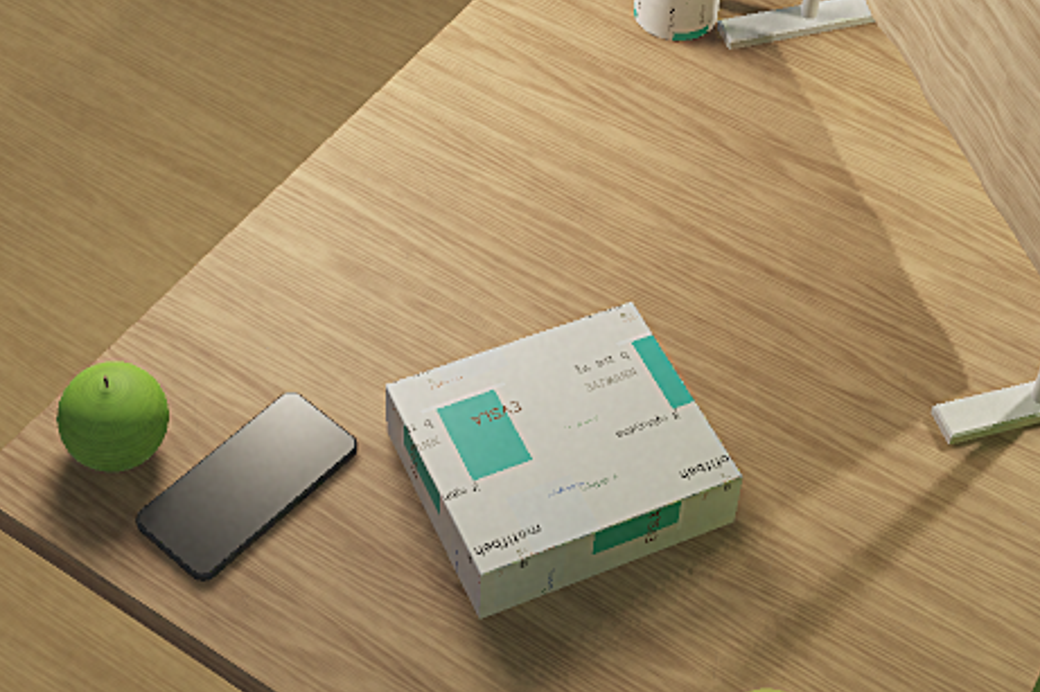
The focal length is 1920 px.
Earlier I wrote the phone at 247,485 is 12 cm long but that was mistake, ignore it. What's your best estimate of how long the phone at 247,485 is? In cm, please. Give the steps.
Distance from the camera: about 134.6 cm
Endpoints: (165, 553), (326, 415)
Apparent span = sqrt((326 - 165)^2 + (553 - 415)^2) = 212 px
Actual span = distance from the camera * apparent span / focal length = 134.6 * 212 / 1920 = 14.9 cm
